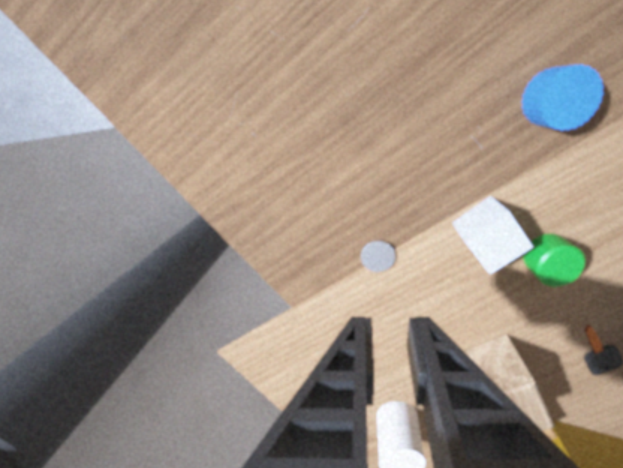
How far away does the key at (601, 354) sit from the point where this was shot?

Approximately 20.4 centimetres.

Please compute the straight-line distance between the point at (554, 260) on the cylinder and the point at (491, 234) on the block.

Approximately 4.5 centimetres.

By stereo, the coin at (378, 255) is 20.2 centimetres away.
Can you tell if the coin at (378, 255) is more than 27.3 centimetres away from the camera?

No.

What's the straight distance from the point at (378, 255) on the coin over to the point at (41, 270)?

Approximately 48.9 centimetres.

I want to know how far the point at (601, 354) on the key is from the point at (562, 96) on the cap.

Approximately 18.9 centimetres.

